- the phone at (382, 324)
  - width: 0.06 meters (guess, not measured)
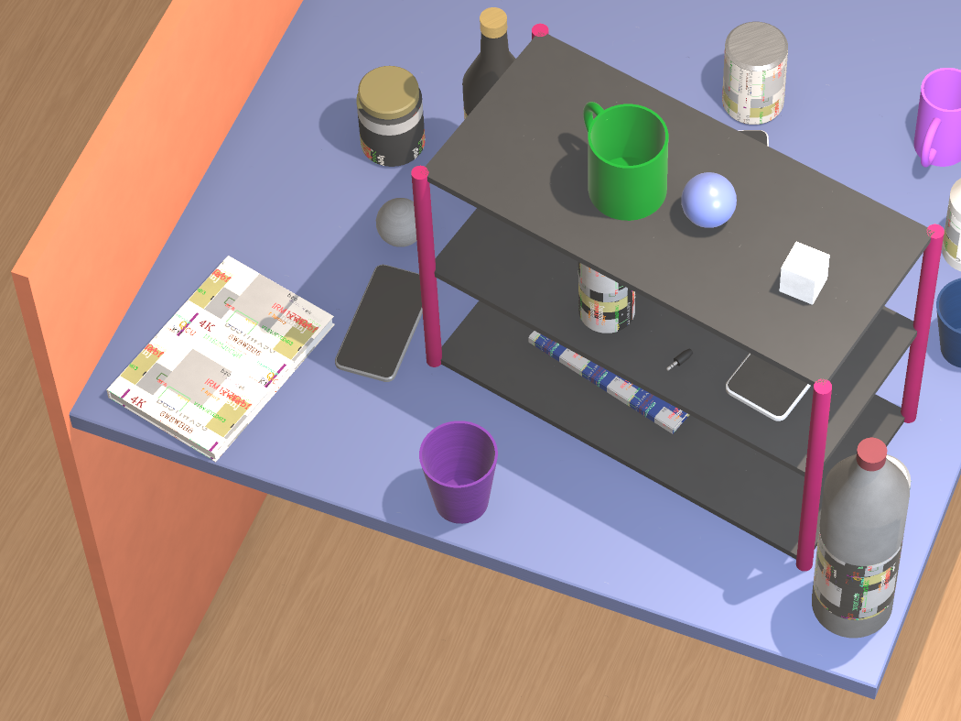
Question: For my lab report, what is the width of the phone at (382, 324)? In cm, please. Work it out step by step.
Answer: Depth ≈ 371.0 cm
Opposite edges: (356, 311), (412, 335)
Apparent size = sqrt((412 - 356)^2 + (335 - 311)^2) = 61 px
Focal length ≈ 3260 px
Actual size = depth * apparent size / focal length = 371.0 * 61 / 3260 = 6.9 cm
